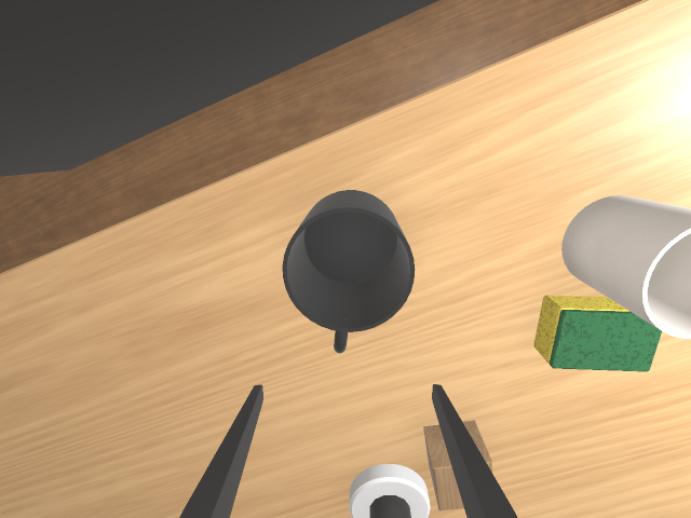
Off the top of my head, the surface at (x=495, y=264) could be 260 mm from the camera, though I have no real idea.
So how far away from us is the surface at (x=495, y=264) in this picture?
It's 336 mm away.

